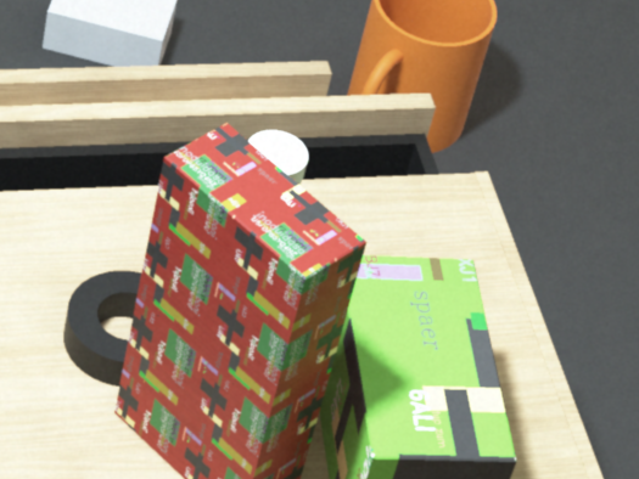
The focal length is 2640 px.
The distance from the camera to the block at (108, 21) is 1.83 metres.
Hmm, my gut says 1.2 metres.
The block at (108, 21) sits 1.83 metres from the camera.
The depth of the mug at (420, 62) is 1.79 metres.
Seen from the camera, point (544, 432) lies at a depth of 1.35 metres.
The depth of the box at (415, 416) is 1.23 metres.
